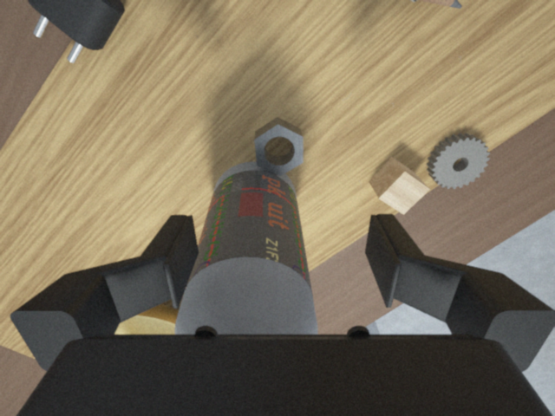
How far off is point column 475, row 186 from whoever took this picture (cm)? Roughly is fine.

25

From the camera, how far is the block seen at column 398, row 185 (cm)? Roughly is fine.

22

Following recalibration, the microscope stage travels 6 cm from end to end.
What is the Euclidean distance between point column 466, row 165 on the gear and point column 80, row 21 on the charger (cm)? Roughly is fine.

26

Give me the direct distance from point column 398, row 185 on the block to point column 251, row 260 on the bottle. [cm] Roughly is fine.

13

